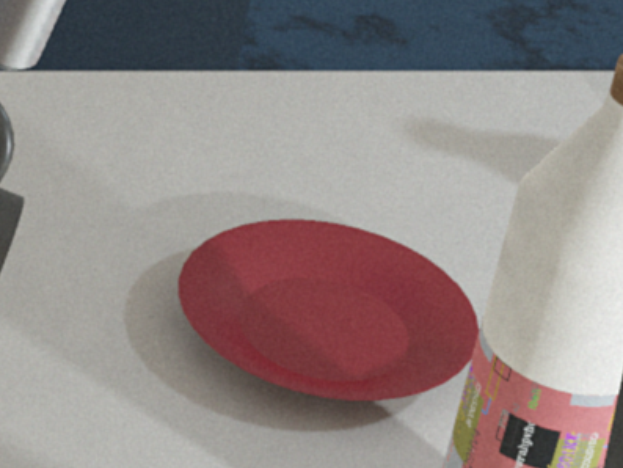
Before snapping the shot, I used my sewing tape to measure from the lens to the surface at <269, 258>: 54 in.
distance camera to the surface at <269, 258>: 54 in.
